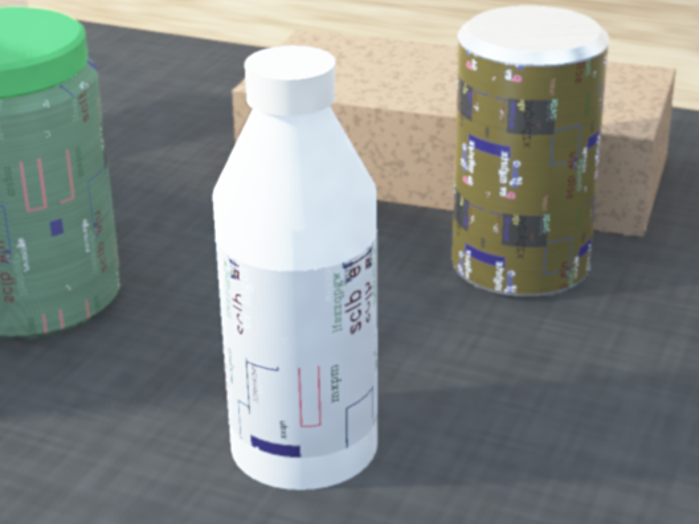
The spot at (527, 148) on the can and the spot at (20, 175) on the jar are 0.22 m apart.
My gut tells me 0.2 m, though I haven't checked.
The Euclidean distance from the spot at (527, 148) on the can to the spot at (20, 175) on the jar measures 0.22 m.
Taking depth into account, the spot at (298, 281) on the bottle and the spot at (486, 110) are 0.16 m apart.
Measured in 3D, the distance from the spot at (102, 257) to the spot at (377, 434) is 0.16 m.
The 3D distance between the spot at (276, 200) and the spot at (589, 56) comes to 0.18 m.
